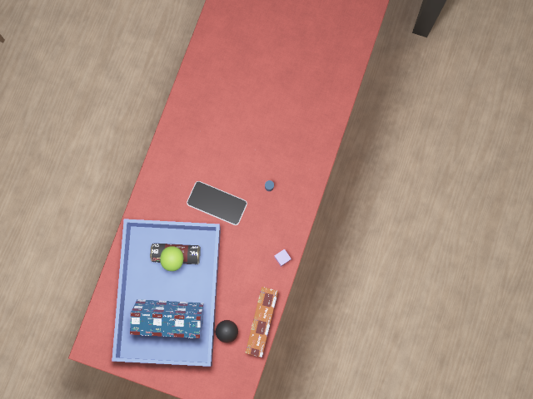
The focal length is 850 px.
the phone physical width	0.08 meters
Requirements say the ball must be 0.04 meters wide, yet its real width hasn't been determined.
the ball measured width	0.06 meters
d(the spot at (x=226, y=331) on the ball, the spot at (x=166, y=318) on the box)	0.17 meters
